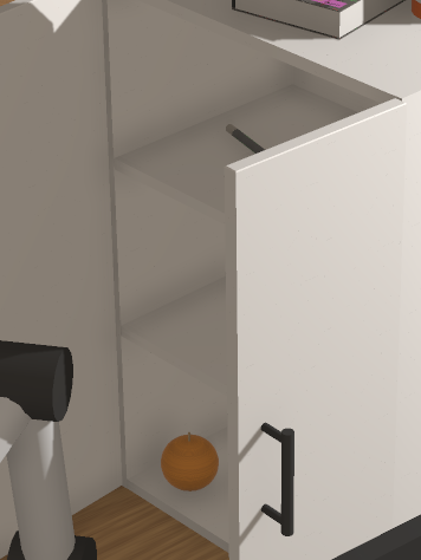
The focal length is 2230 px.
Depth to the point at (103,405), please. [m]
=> 2.33 metres
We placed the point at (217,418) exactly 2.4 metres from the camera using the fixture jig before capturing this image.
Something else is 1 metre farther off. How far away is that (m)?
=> 3.4 metres
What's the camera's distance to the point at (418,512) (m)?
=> 2.05 metres
